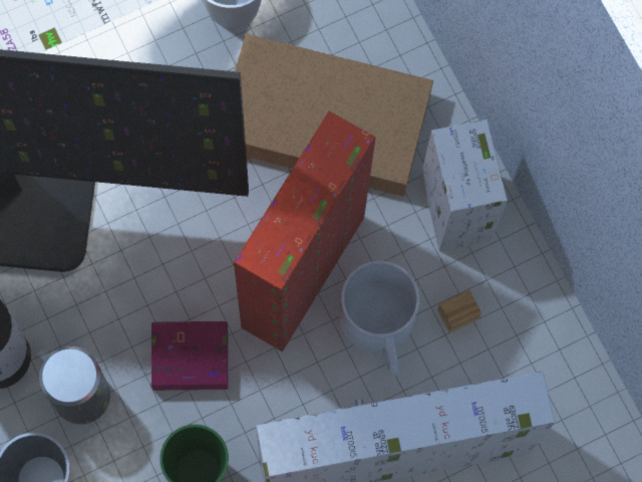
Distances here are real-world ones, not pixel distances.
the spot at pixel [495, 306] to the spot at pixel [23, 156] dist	0.6m.
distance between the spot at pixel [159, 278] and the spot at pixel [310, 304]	0.2m.
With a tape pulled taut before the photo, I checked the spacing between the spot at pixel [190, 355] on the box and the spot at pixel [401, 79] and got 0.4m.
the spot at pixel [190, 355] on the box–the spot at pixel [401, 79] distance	0.4m.
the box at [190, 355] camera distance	2m.
